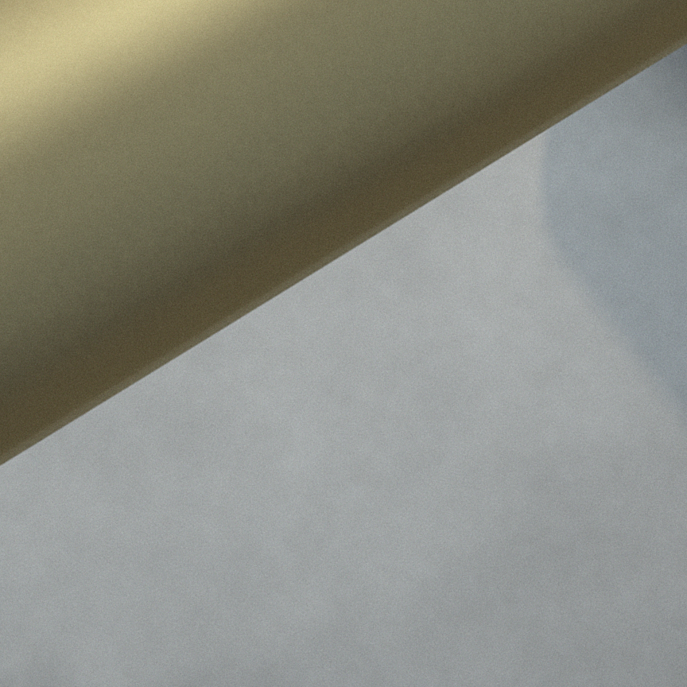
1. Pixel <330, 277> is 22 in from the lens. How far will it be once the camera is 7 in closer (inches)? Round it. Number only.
15
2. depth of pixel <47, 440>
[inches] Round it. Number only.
21
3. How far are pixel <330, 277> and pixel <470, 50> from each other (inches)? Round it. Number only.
15
